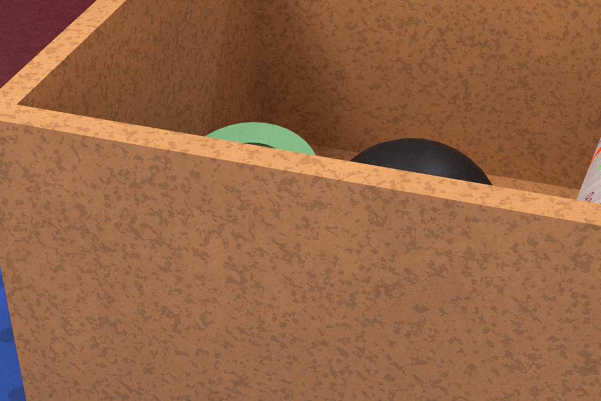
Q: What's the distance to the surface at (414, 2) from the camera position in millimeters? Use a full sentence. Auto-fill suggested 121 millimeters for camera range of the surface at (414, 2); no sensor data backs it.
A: The camera is separated from the surface at (414, 2) by 559 millimeters.
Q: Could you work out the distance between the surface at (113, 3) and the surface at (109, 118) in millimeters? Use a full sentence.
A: The vector from the surface at (113, 3) to the surface at (109, 118) has a length of 39 millimeters.
